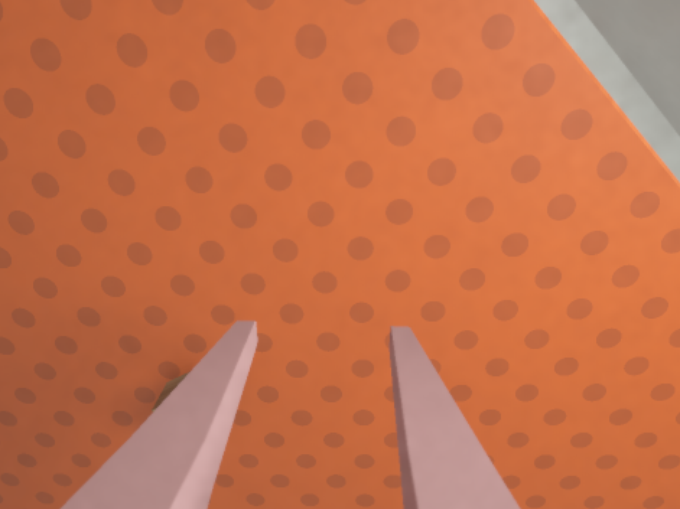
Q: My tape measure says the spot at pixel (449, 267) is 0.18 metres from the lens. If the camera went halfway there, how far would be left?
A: 0.09 metres
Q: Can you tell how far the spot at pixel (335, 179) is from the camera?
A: 0.165 metres
